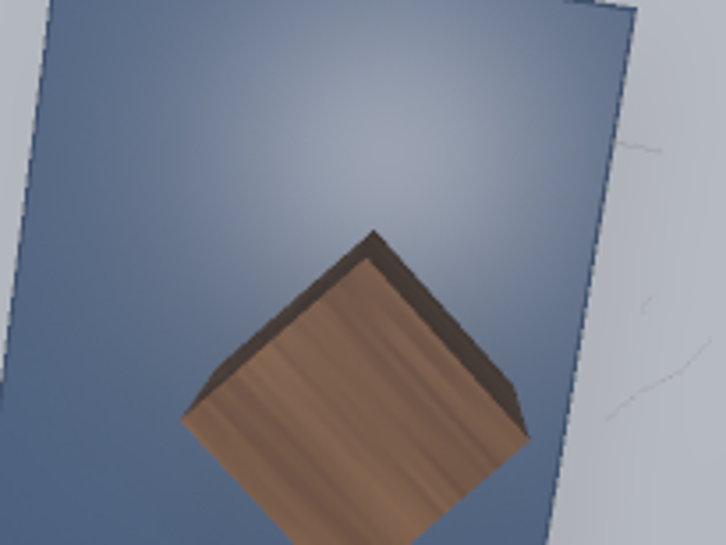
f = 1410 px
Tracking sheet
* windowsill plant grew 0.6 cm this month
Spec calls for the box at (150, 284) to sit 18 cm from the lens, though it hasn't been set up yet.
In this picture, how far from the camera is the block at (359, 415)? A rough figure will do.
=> In camera coordinates, the block at (359, 415) has a depth of 18 cm.
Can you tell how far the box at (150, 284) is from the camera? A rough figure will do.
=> Along the camera's viewing axis, the box at (150, 284) is 22 cm out.
